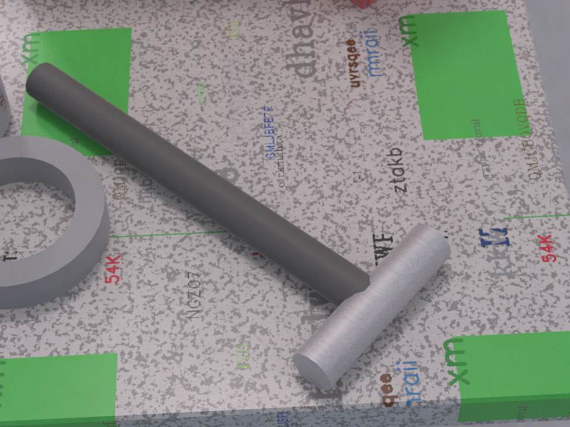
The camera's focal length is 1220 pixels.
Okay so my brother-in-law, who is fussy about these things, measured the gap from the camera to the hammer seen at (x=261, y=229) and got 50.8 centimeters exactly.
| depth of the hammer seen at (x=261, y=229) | 50.8 centimeters. |
